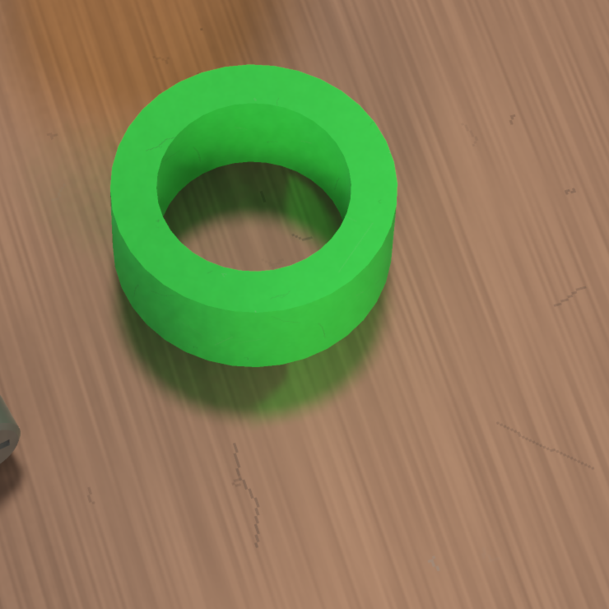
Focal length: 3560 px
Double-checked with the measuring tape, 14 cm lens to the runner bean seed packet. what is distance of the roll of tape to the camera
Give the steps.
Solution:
True span ≈ 4.6 cm
Endpoints: (111, 207), (394, 223)
Span in the image = √((394 − 111)² + (223 − 207)²) = 283 px
Depth = focal length × true span / span in the image = 3560 × 4.6 / 283 = 57.9 cm
